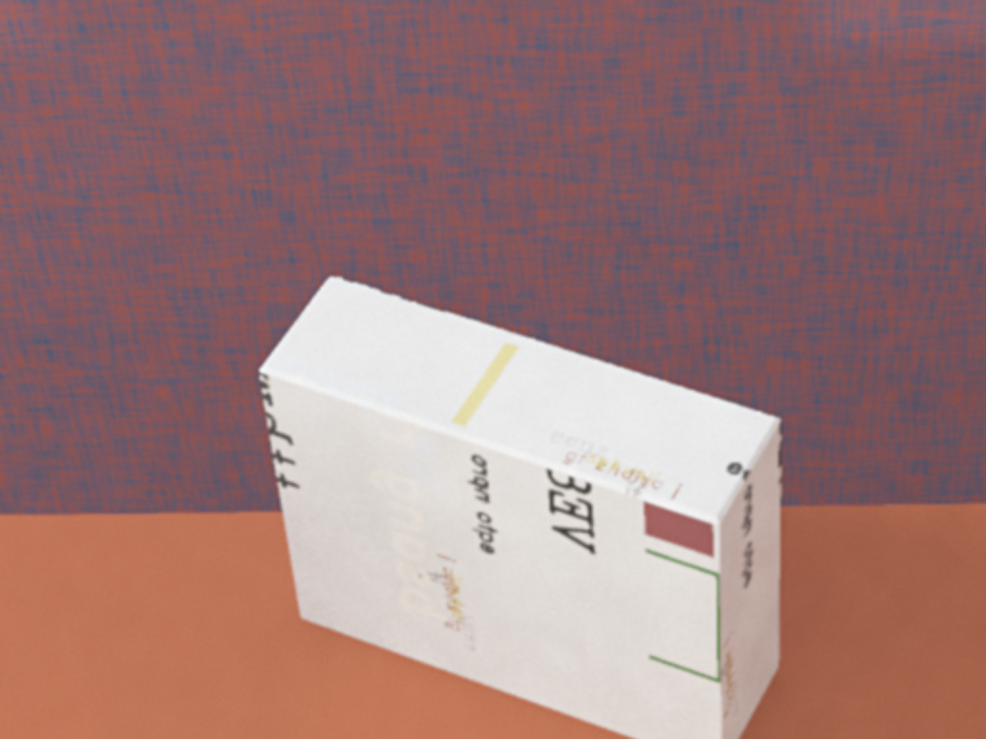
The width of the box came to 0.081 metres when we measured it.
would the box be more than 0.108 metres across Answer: No
